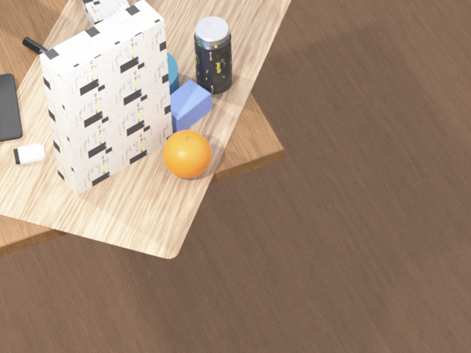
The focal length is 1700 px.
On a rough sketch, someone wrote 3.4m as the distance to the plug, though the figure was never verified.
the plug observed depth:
2.82m
